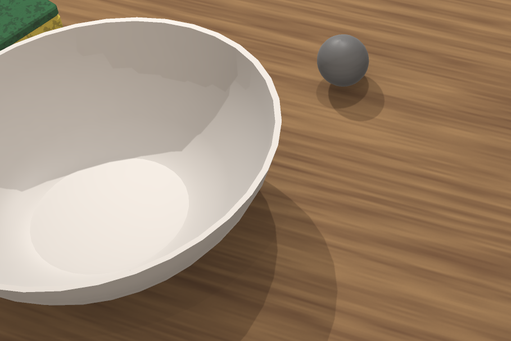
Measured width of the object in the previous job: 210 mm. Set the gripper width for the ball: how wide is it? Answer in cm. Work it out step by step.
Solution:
Depth ≈ 76.3 cm
Edge pixels: (324, 42), (360, 78)
Span in pixels = sqrt((360 - 324)^2 + (78 - 42)^2) = 51 px
Focal length ≈ 1500 px
Actual span = depth * span in pixels / focal length = 76.3 * 51 / 1500 = 2.6 cm
